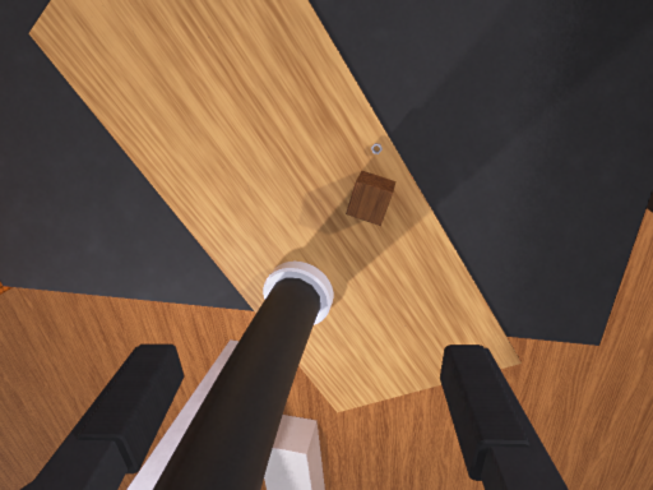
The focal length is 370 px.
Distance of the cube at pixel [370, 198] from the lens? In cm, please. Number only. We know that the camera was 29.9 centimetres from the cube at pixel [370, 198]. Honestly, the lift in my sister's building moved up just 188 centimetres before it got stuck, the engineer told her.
29.9

